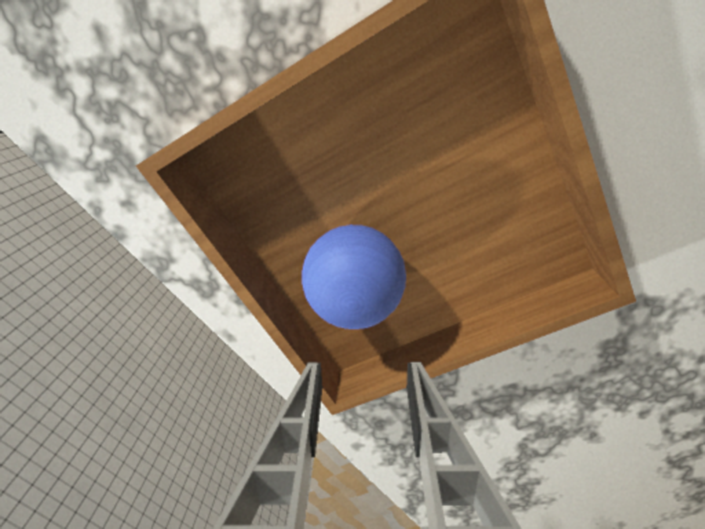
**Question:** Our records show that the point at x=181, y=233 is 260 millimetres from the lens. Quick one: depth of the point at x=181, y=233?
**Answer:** The camera is 260 millimetres from the point at x=181, y=233.

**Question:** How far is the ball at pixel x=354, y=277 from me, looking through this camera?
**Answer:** The camera is 205 millimetres from the ball at pixel x=354, y=277.

